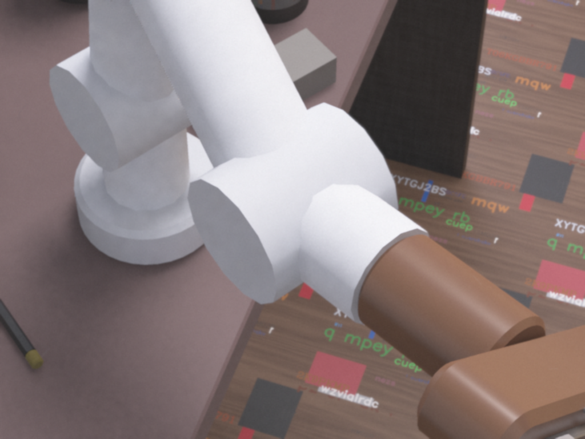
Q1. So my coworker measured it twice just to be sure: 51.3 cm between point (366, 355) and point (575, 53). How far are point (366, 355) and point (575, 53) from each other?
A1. 51.3 cm.

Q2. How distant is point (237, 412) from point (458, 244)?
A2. 32.6 cm.

